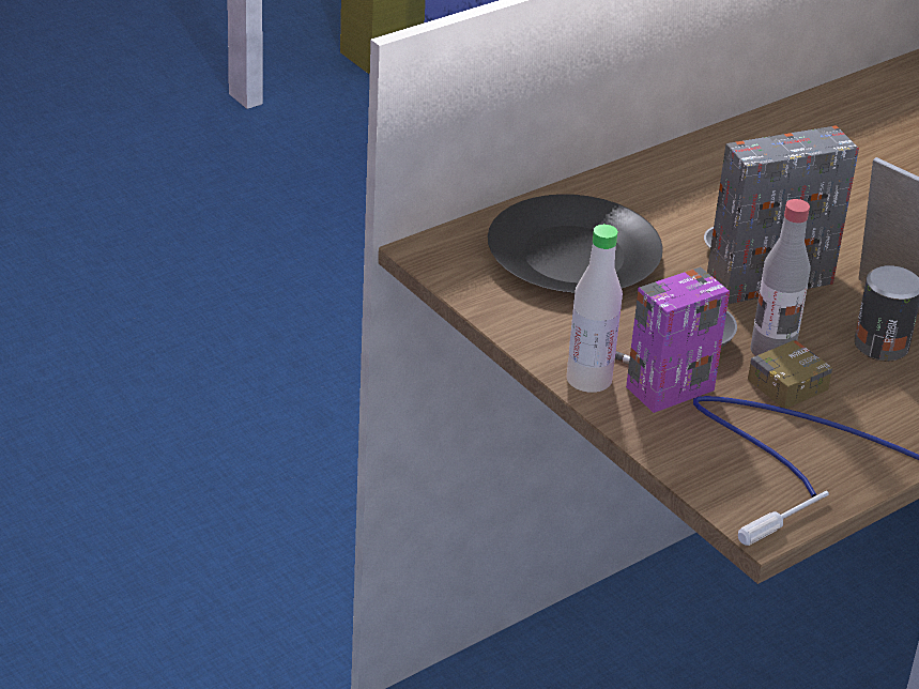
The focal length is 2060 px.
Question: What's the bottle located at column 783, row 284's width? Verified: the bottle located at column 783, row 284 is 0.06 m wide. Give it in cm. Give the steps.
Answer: Physical span = 6.0 cm (as stated)
So the width is 6.0 cm.
